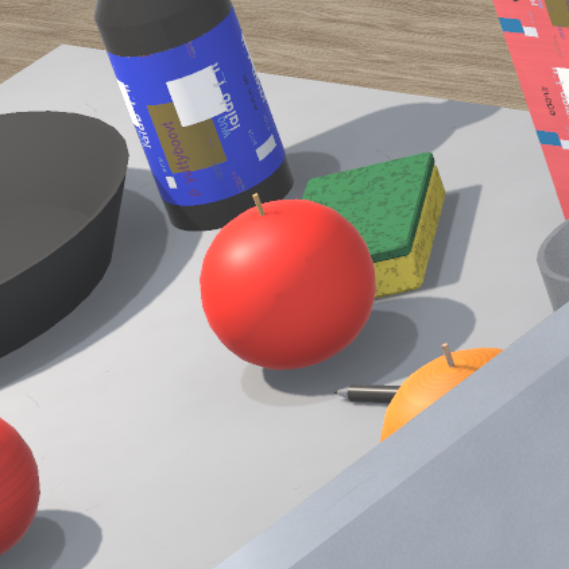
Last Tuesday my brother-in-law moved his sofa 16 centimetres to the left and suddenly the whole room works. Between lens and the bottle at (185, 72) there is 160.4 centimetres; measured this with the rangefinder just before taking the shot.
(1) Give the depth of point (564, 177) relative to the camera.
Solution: about 152.6 centimetres
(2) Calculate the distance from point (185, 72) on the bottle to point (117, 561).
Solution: about 24.5 centimetres
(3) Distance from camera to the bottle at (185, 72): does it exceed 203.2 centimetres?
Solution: nope
